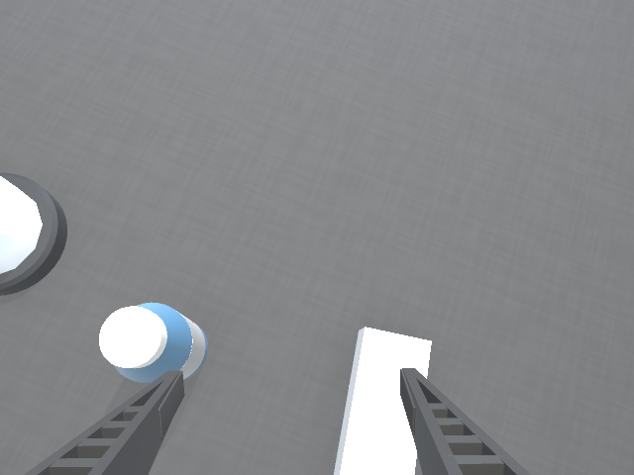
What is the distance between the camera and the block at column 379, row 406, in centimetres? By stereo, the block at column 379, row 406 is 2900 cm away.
2900 cm can't be right. It looks like about 32.7 cm.

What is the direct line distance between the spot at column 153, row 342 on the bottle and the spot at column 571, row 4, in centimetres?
49 cm

